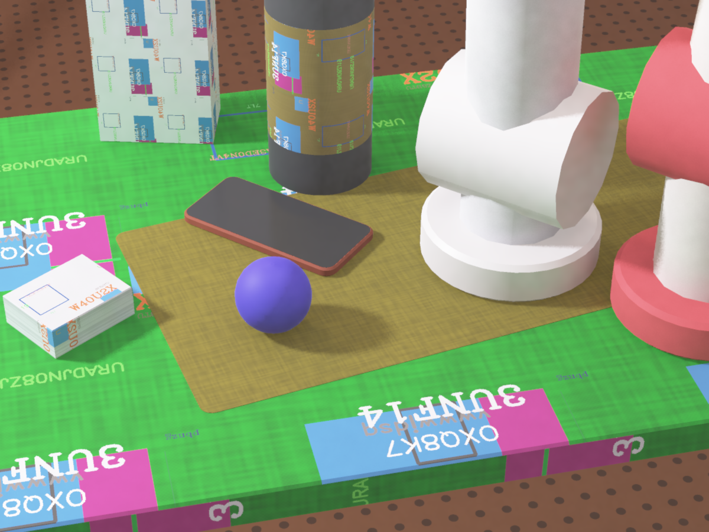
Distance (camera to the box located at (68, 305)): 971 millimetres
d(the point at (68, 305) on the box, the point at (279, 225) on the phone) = 166 millimetres
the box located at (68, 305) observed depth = 971 millimetres
